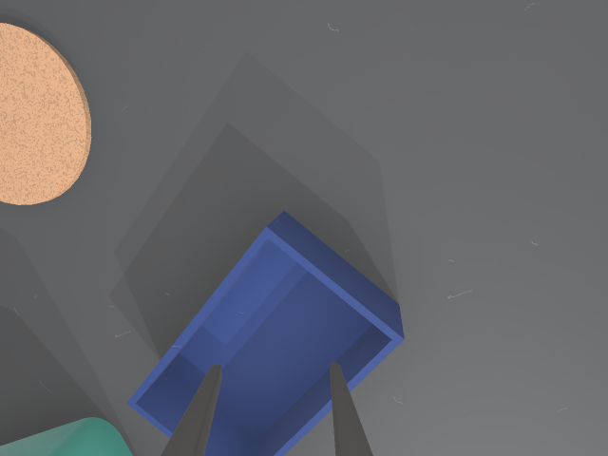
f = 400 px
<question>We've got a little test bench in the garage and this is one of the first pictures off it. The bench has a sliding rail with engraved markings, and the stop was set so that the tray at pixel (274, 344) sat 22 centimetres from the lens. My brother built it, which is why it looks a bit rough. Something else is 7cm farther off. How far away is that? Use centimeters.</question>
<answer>29cm</answer>
